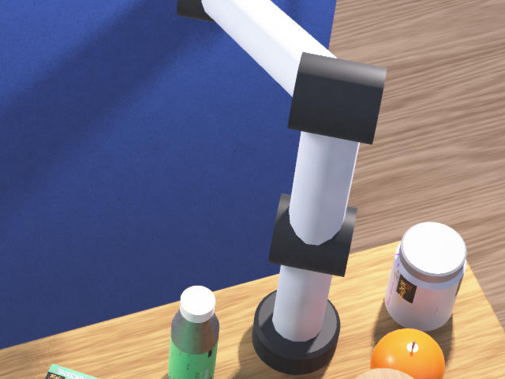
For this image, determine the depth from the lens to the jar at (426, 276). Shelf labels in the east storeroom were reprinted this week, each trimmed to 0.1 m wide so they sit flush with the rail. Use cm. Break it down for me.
Physical size ~ 6.6 cm
Edges: (391, 267), (460, 285)
Apparent size = sqrt((460 - 391)**2 + (285 - 267)**2) = 71 px
Focal length ~ 1700 px
Distance = focal length * physical size / apparent size = 1700 * 6.6 / 71 = 158.0 cm
